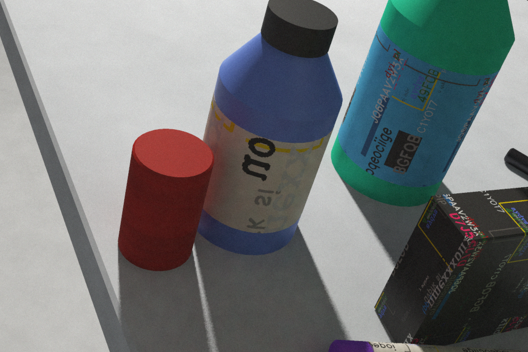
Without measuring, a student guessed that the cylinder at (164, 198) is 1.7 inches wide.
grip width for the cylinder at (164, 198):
1.3 inches
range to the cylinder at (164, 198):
10.7 inches
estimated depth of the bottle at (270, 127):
10.9 inches
